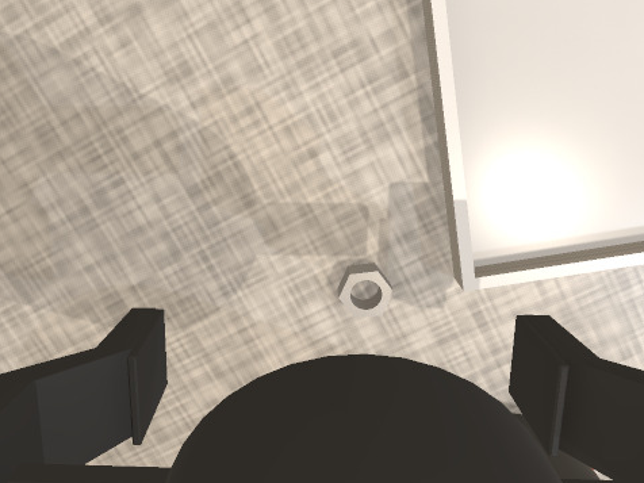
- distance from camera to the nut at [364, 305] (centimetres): 20.4
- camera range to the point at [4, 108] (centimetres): 18.4
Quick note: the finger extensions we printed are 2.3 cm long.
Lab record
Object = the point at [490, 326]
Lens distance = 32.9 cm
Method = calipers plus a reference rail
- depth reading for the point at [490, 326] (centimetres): 32.9
